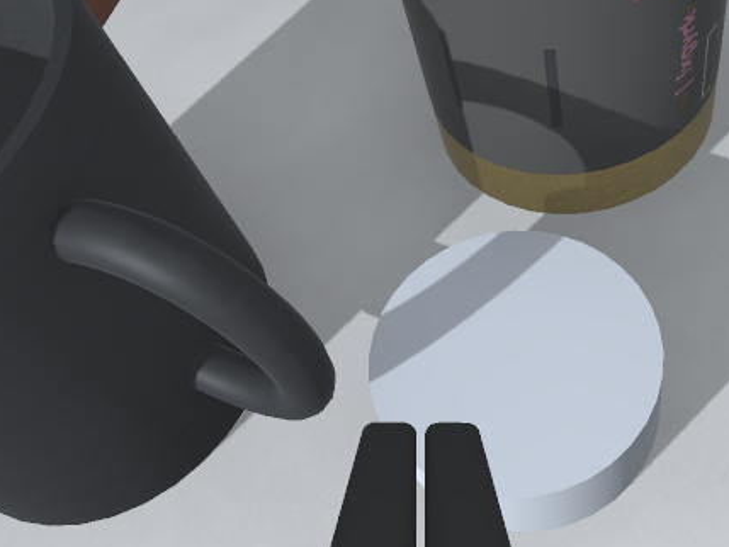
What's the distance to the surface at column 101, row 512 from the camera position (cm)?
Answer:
18.3 cm
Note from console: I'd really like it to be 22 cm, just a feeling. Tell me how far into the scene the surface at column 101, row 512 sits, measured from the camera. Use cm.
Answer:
18.3 cm
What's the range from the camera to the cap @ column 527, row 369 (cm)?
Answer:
15.5 cm
